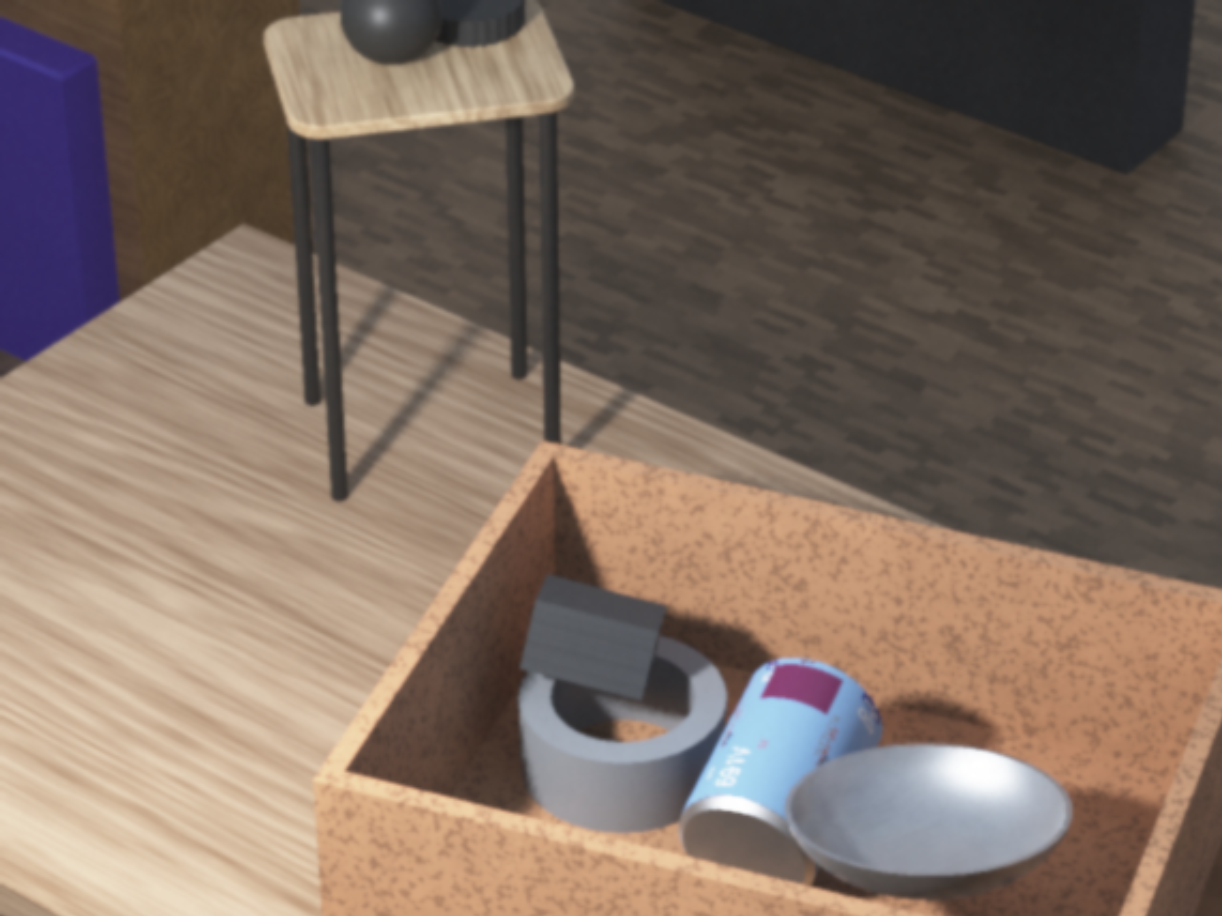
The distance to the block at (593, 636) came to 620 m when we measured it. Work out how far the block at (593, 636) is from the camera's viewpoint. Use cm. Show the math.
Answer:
620 m can't be right, so I'll go by the picture.
Real span ≈ 6.6 cm
Endpoints: (530, 620), (652, 652)
Span in pixels = √((652 − 530)² + (652 − 620)²) = 126 px
Focal length ≈ 3840 px
Distance from the camera = focal length × real span ÷ span in pixels = 3840 × 6.6 ÷ 126 = 201.1 cm
